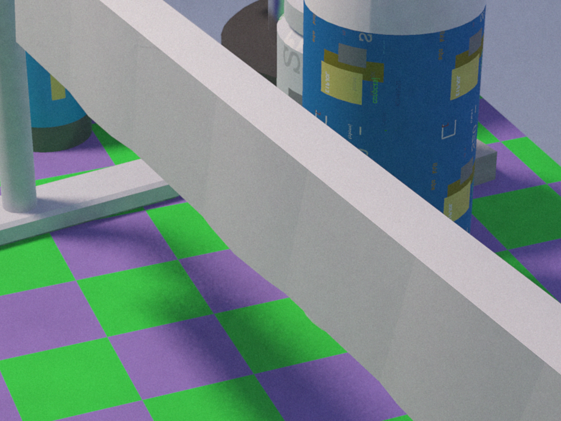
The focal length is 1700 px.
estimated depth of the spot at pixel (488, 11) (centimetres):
343.1
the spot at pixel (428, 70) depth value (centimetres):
68.6
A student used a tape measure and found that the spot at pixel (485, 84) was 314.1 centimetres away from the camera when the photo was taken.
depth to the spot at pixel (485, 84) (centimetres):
314.1
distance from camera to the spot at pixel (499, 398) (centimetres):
46.6
